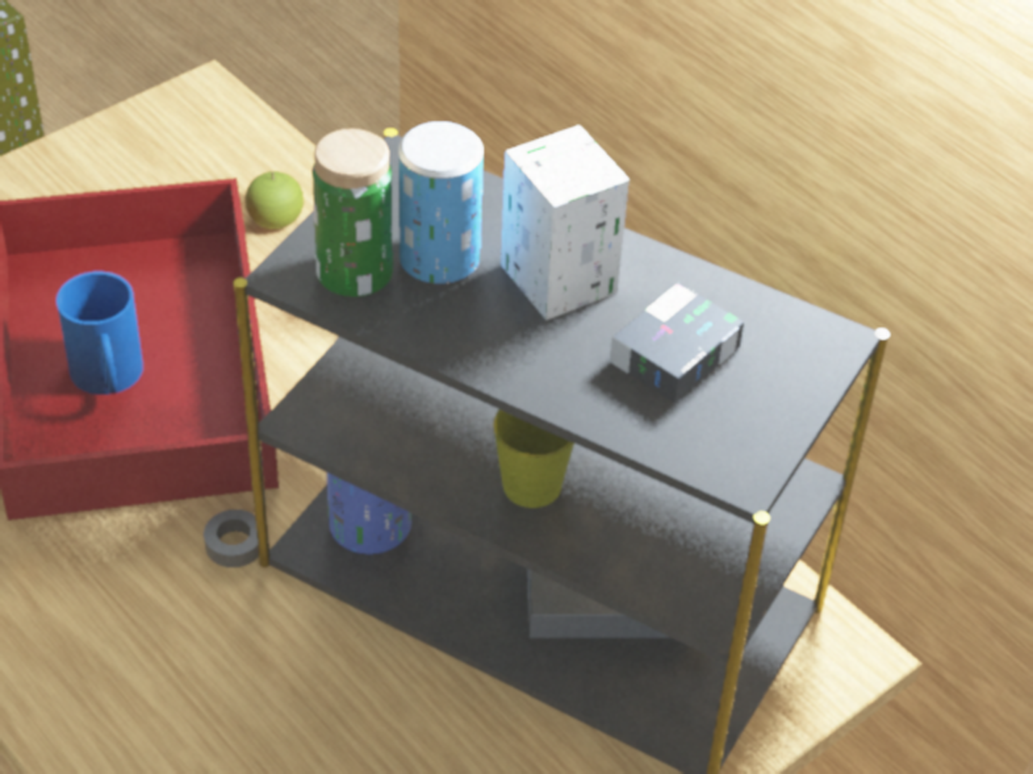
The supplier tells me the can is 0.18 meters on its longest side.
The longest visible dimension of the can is 0.18 meters.
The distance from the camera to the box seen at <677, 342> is 2.16 meters.
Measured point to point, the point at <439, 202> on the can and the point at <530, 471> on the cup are 0.34 meters apart.
